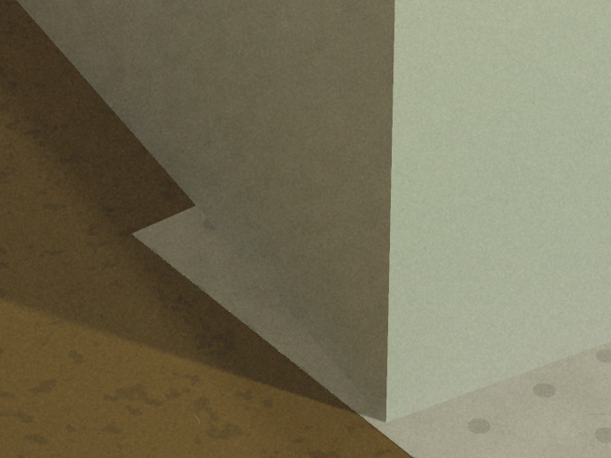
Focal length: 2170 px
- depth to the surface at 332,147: 0.6 metres
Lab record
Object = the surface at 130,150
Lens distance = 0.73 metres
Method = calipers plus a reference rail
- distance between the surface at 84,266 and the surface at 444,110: 0.16 metres
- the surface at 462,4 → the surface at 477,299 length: 0.1 metres
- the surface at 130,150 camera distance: 0.73 metres
